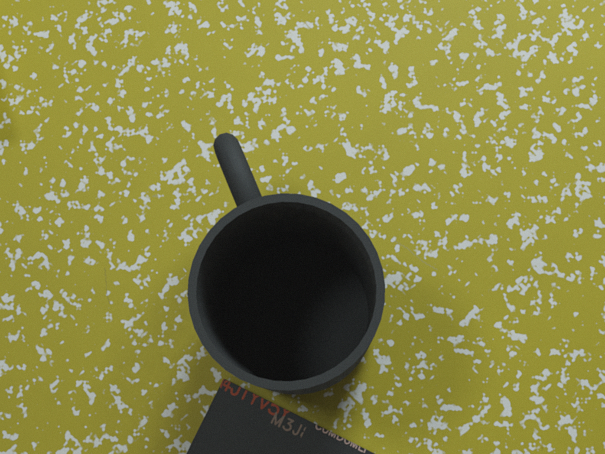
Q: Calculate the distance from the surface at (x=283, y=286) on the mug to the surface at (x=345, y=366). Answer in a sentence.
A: Measured in 3D, the distance from the surface at (x=283, y=286) on the mug to the surface at (x=345, y=366) is 3.9 inches.
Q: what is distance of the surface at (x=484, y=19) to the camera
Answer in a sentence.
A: The depth at the surface at (x=484, y=19) is 18.3 inches.
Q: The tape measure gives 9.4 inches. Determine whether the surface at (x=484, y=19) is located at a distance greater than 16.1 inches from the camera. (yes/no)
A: No.
